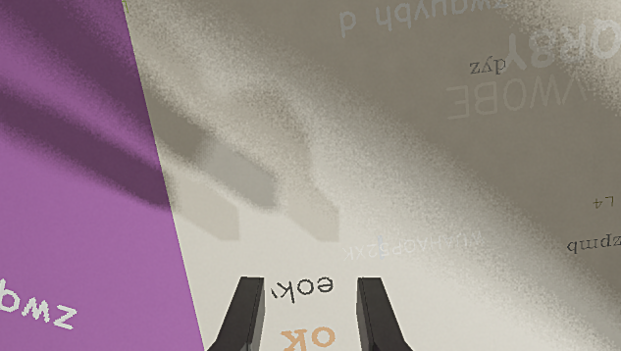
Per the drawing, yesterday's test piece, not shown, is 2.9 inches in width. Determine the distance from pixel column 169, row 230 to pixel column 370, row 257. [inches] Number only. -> 3.2
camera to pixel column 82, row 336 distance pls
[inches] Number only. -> 7.5
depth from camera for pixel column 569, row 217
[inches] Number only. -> 6.8
